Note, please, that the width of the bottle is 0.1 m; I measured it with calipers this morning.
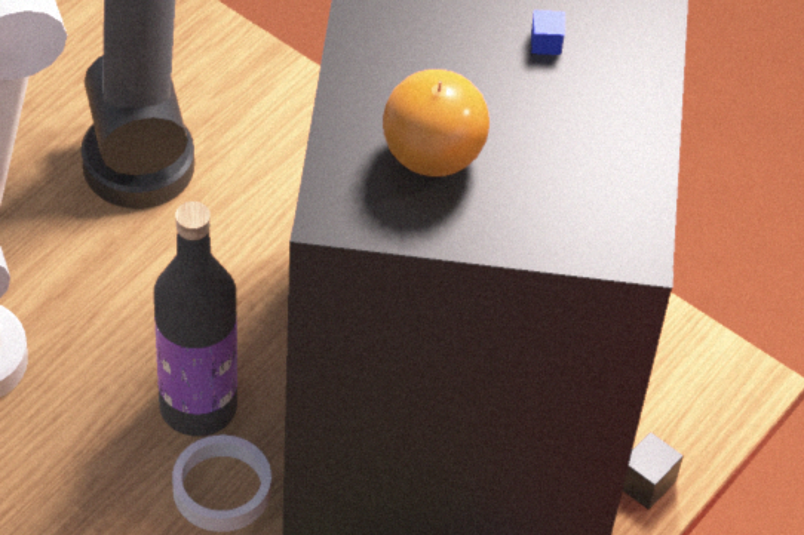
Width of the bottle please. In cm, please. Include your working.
Actual span = 10.0 cm (your figure)
No estimate is needed, so the answer is 10.0 cm.
